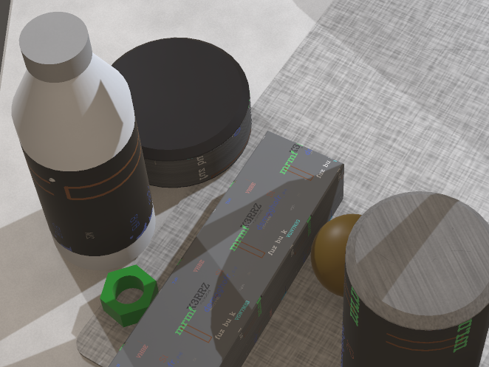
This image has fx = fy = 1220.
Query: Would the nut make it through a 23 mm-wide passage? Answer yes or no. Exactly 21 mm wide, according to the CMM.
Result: yes
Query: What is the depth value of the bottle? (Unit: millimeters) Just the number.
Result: 424
